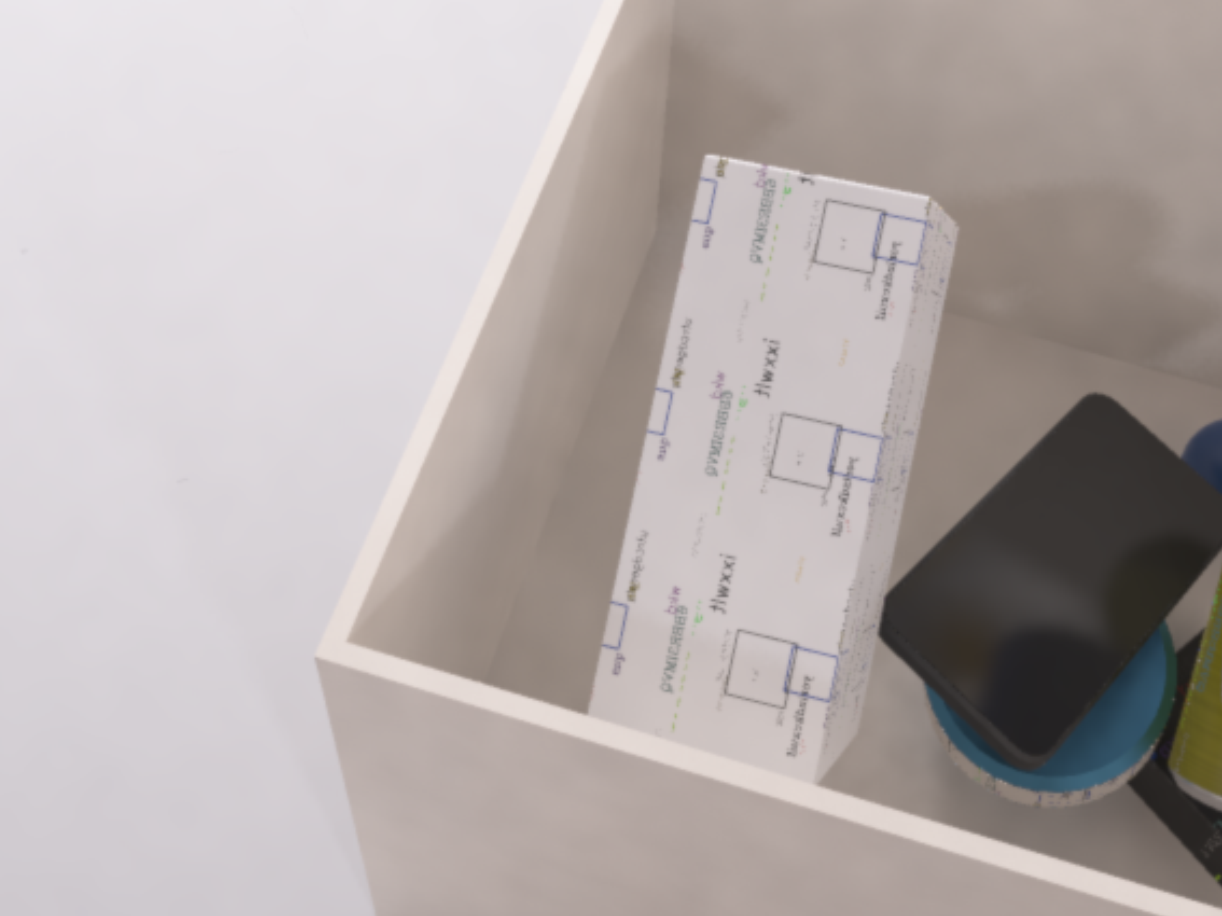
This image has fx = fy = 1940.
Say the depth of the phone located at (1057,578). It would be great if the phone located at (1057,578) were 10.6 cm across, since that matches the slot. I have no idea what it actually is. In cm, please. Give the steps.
True span ≈ 6.9 cm
Endpoints: (981, 501), (1137, 649)
Apparent span = √((1137 - 981)² + (649 - 501)²) = 215 px
Depth = focal length · true span / apparent span = 1940 · 6.9 / 215 = 62.3 cm
